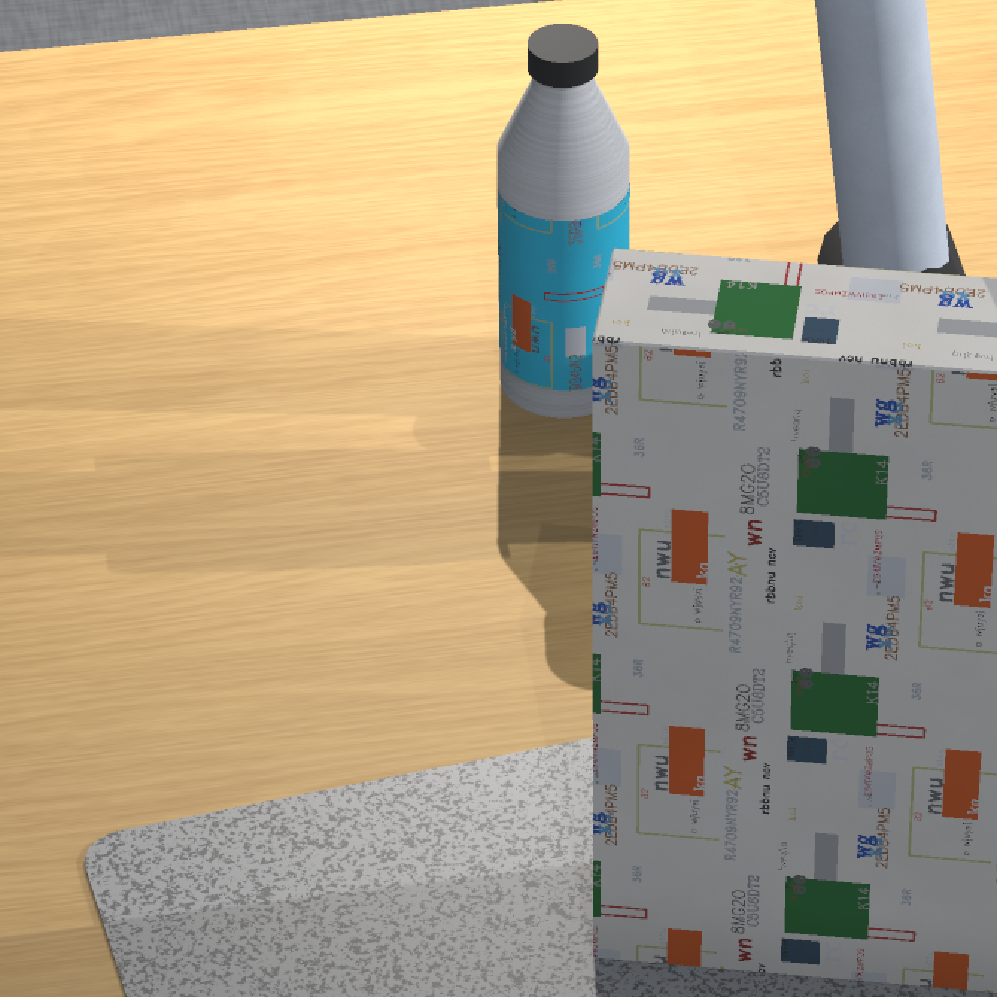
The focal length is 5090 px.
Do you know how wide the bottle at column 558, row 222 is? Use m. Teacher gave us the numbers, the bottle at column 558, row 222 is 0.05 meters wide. 0.05 meters wide.
